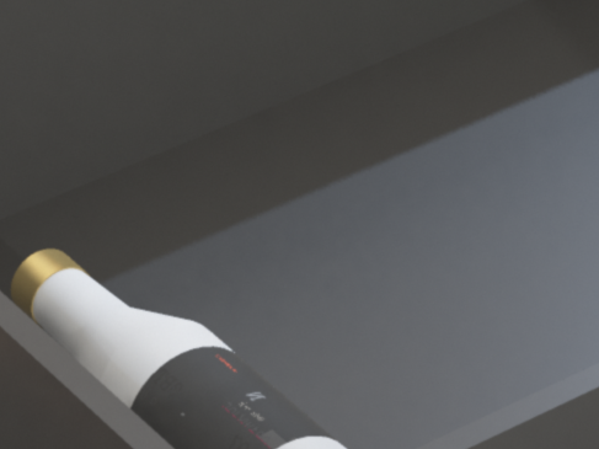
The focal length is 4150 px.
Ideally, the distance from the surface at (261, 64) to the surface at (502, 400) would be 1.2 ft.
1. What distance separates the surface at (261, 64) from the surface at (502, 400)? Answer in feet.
0.8 ft
